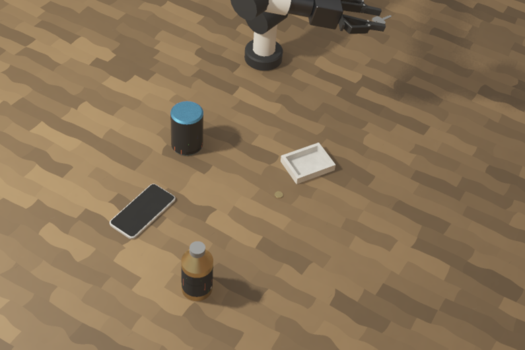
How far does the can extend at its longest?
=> 0.12 meters.
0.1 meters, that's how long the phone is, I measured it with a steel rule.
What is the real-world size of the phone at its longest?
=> 0.1 meters.
